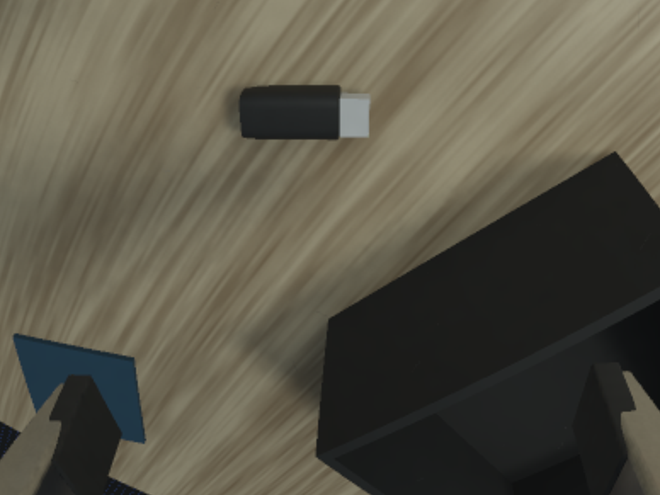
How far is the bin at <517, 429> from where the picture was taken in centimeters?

The bin at <517, 429> has a depth from the camera of 26.7 centimetres.

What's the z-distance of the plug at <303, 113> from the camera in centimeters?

Along the camera's viewing axis, the plug at <303, 113> is 17.4 centimetres out.

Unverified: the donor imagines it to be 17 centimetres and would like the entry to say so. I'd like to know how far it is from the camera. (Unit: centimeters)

The plug at <303, 113> is at a depth of 17.4 centimetres.

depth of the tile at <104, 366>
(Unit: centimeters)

The distance between the lens and the tile at <104, 366> is 26 centimetres.

